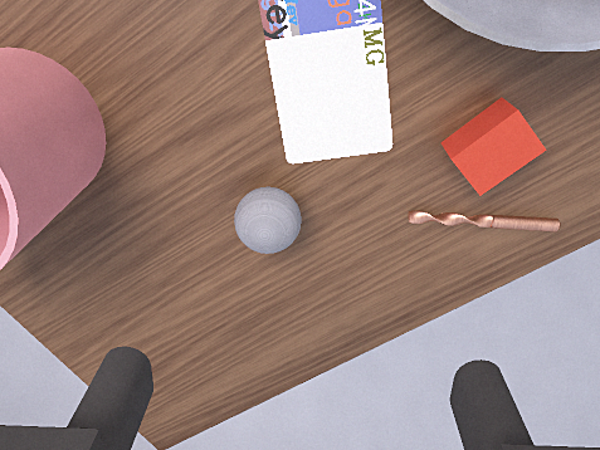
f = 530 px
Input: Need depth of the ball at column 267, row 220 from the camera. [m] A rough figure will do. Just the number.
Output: 0.25
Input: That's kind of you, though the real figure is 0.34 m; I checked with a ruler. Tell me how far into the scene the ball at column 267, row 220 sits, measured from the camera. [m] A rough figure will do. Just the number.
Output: 0.34
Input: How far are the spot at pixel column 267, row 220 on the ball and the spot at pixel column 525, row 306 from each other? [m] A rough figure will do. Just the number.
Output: 1.56
